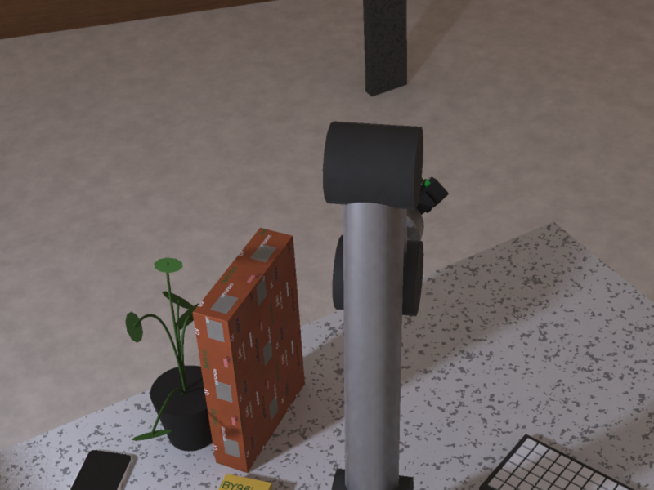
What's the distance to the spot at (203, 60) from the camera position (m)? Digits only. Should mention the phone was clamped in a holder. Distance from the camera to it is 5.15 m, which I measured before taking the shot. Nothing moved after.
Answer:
5.15
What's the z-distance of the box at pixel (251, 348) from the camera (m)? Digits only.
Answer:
2.05
